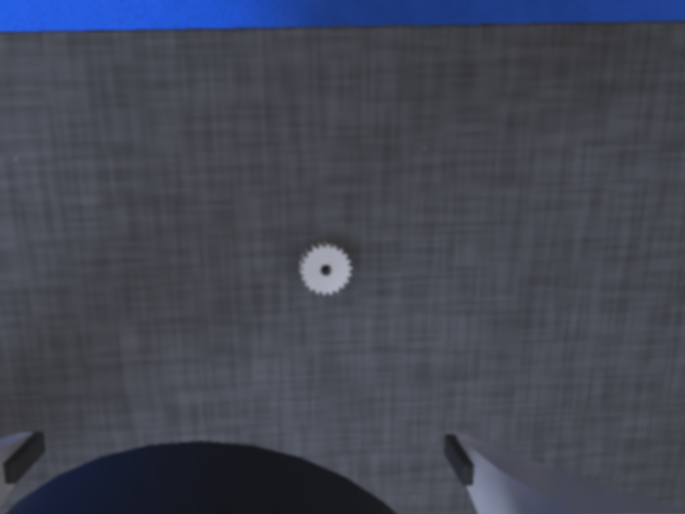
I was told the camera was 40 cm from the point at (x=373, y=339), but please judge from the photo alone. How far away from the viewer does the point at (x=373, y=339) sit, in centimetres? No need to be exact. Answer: 35
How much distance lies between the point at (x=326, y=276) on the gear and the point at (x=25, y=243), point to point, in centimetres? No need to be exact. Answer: 20
